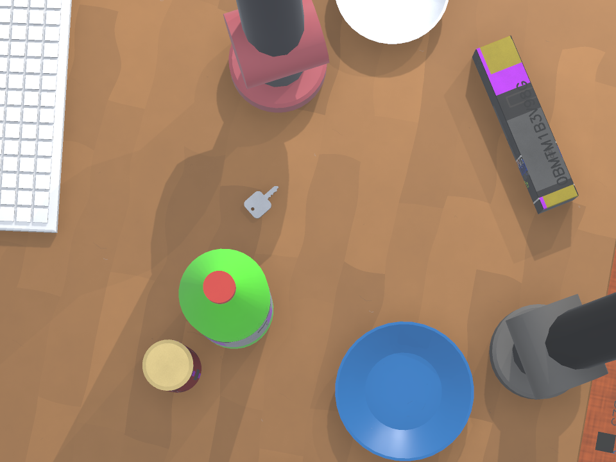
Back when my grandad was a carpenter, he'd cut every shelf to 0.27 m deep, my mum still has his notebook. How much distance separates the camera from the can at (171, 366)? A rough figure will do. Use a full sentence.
In camera coordinates, the can at (171, 366) has a depth of 1.6 m.

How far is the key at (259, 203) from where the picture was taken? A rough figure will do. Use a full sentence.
The camera is separated from the key at (259, 203) by 1.8 m.

